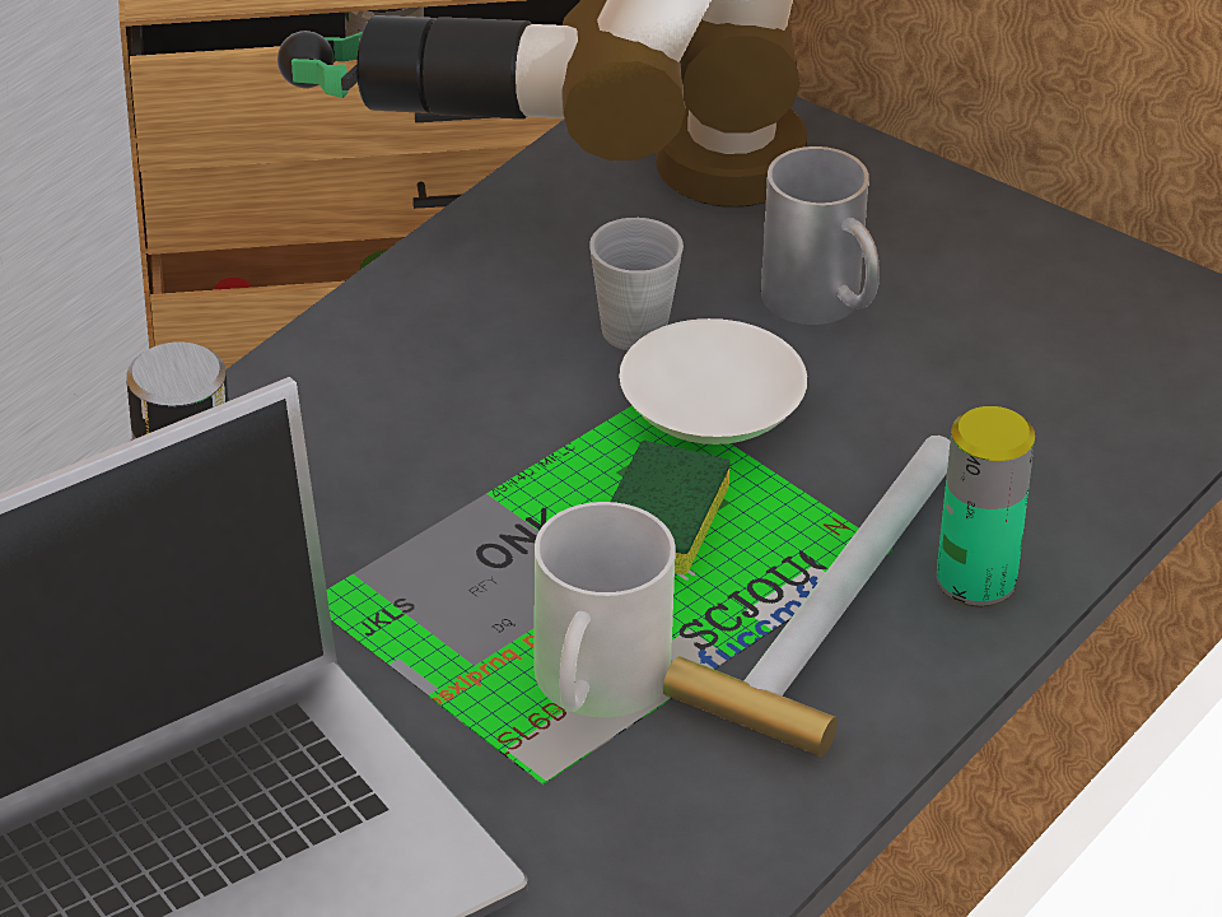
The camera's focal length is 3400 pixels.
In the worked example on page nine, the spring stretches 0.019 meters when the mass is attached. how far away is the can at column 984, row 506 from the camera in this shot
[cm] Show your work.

Physical size ≈ 5.2 cm
Endpoints: (944, 501), (1025, 510)
Apparent size = √((1025 - 944)² + (510 - 501)²) = 81 px
Depth = focal length · physical size / apparent size = 3400 · 5.2 / 81 = 218.3 cm
